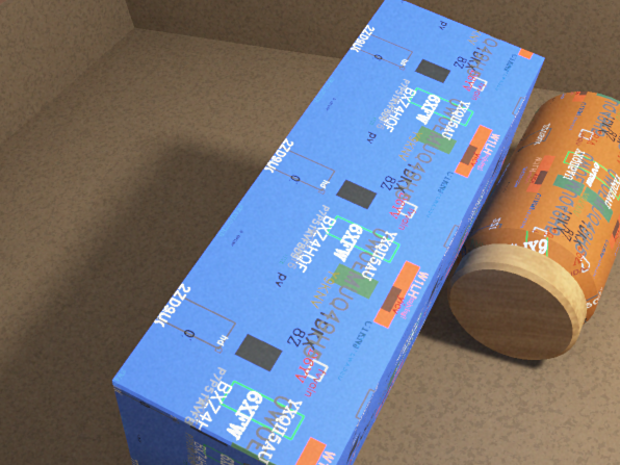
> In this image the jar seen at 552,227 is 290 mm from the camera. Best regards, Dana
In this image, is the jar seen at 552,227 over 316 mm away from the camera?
no
